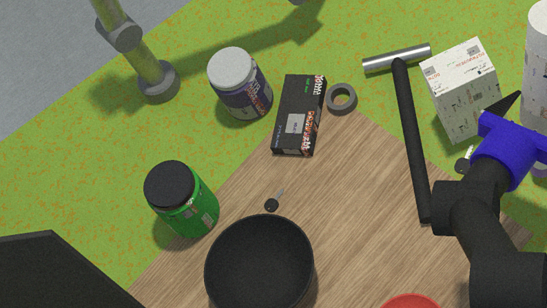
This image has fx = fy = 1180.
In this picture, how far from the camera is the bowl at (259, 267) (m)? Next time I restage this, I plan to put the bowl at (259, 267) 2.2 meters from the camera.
approximately 1.8 meters
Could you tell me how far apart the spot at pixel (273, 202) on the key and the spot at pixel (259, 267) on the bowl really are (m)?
approximately 0.1 meters
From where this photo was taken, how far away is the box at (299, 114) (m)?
approximately 1.9 meters
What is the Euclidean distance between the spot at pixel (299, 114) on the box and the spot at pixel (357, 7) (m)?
approximately 0.2 meters
